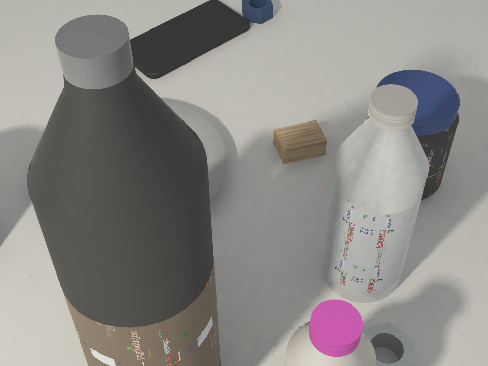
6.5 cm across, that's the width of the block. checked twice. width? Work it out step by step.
Physical span ≈ 6.5 cm (given)
There's nothing to calculate: the width is 6.5 cm.
